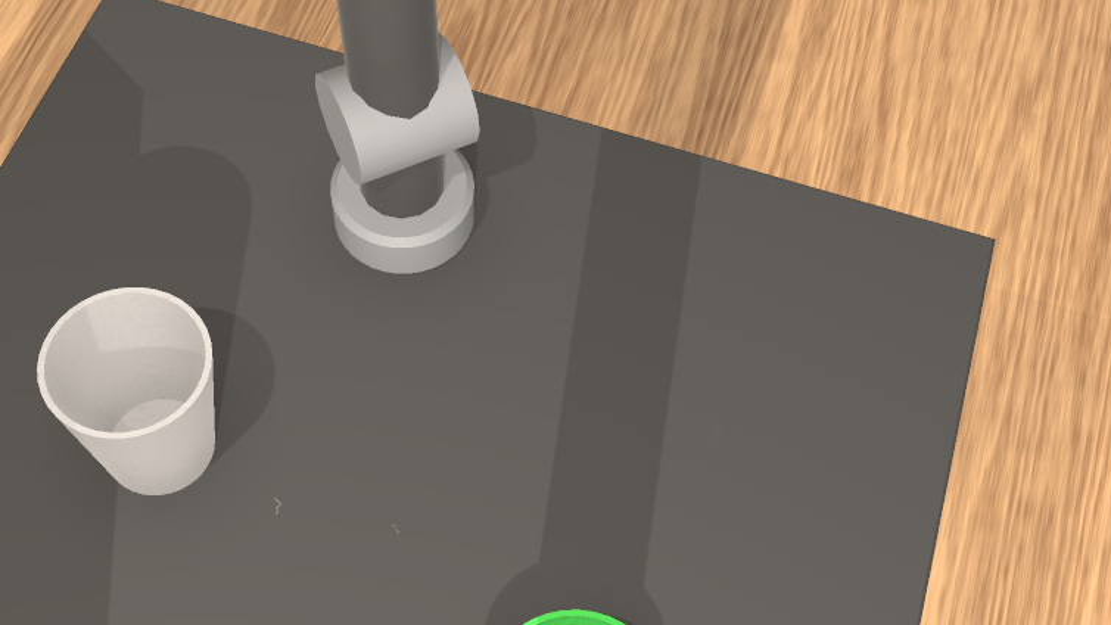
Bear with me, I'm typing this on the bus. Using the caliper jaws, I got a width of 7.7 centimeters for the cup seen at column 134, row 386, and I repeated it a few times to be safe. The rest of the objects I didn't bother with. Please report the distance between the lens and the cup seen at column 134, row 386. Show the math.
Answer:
Real size = 7.7 cm (from the question)
Edges: (72, 308), (211, 455)
Size in the image = sqrt((211 - 72)^2 + (455 - 308)^2) = 202 px
Focal length ≈ 1580 px
Depth = focal length * real size / size in the image = 1580 * 7.7 / 202 = 60.2 cm
